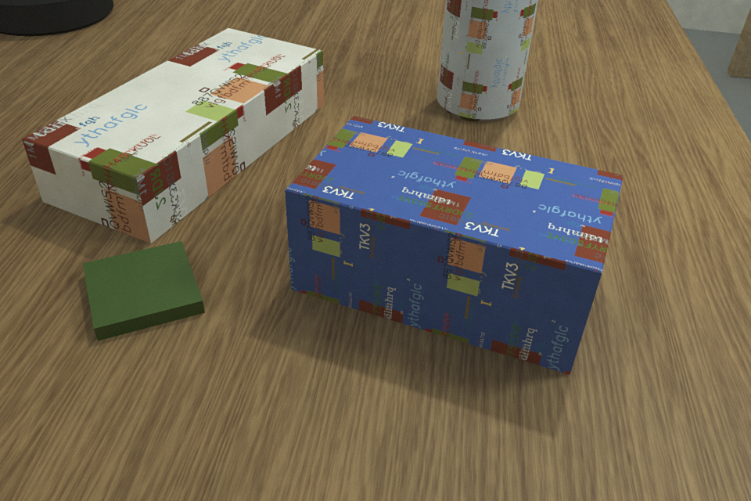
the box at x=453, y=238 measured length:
15.7 cm
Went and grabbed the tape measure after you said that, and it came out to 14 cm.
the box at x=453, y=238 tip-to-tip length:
14 cm
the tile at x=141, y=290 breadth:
4.9 cm
